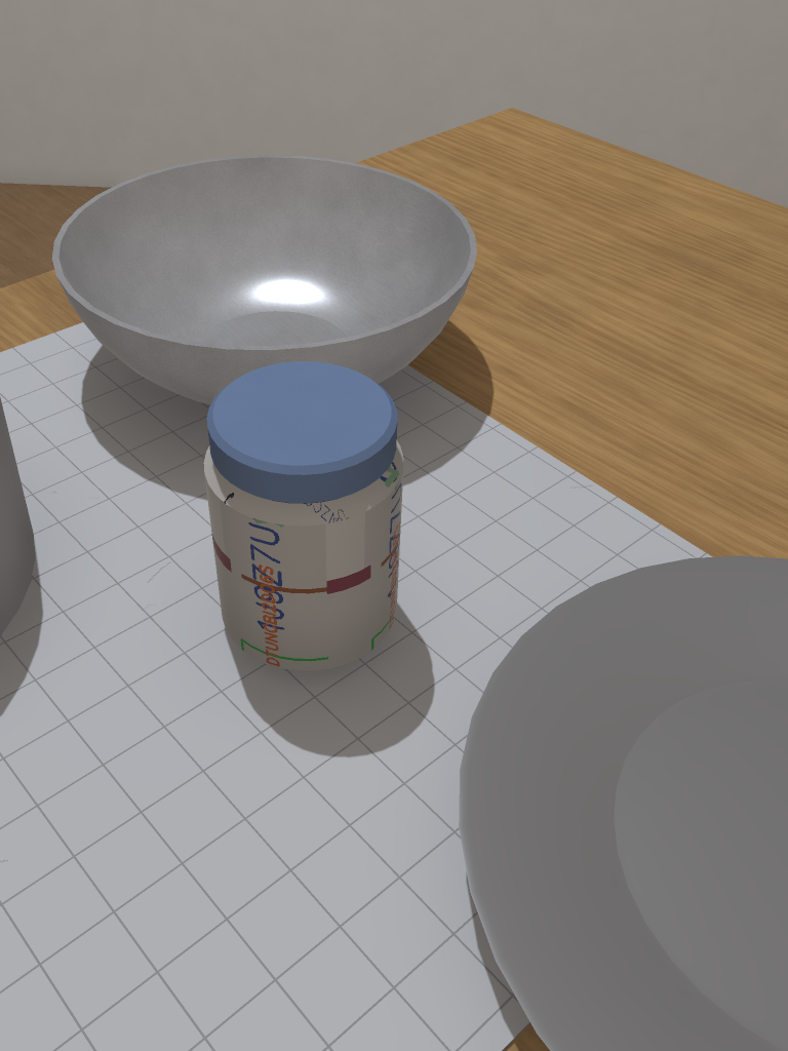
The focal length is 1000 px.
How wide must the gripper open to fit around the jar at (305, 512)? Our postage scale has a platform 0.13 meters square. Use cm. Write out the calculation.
Depth ≈ 33.0 cm
Edges: (209, 516), (400, 516)
Apparent size = 400 − 209 = 191 px
Actual size = depth × apparent size / focal length = 33.0 × 191 / 1000 = 6.3 cm
